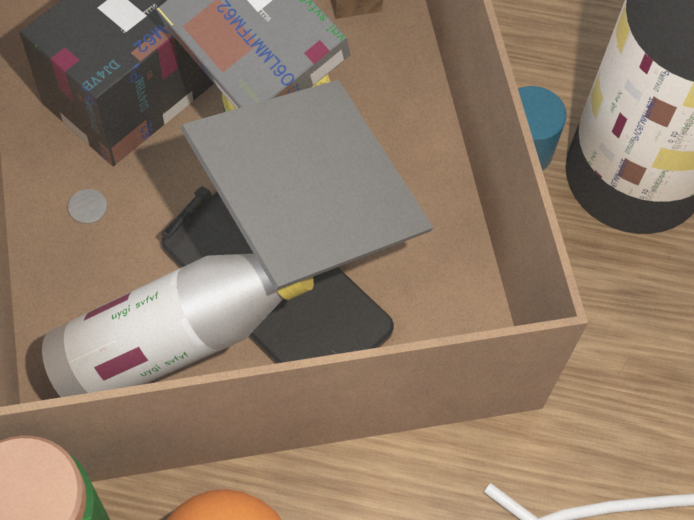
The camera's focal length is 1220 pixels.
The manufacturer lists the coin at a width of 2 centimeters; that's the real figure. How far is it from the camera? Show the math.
True size = 2.0 cm (given)
Edge pixels: (68, 206), (106, 206)
Apparent size = 106 - 68 = 38 px
Distance from the camera = focal length * true size / apparent size = 1220 * 2.0 / 38 = 64.2 cm
